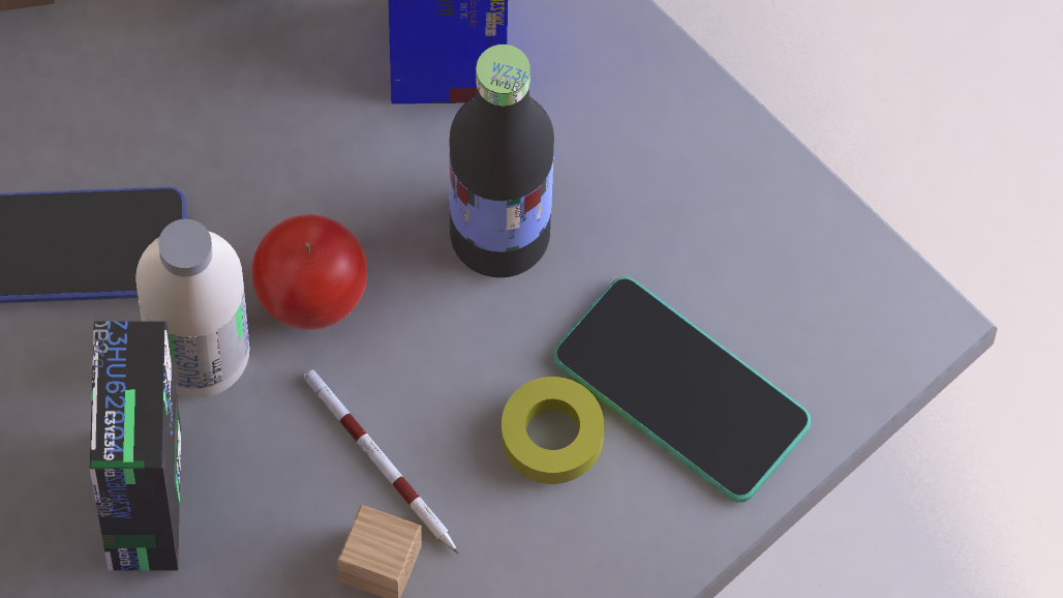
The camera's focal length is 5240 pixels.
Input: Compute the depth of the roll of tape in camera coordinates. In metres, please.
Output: approx. 3.06m
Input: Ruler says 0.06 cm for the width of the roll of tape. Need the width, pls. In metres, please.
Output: I think there's been a mix-up: it looks like 0.06m, not 0.06 cm.
